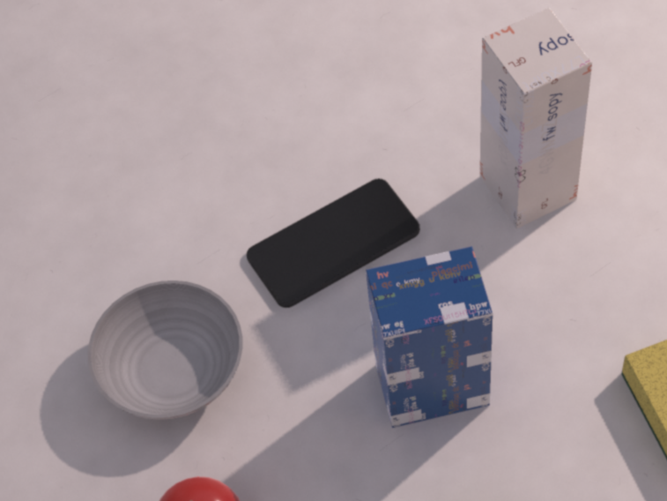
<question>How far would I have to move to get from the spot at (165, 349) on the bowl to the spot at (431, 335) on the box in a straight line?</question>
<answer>0.29 meters</answer>
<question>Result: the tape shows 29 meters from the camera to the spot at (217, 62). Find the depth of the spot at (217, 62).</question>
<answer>That 29 meters doesn't fit this picture. I'd estimate 1.58 meters.</answer>
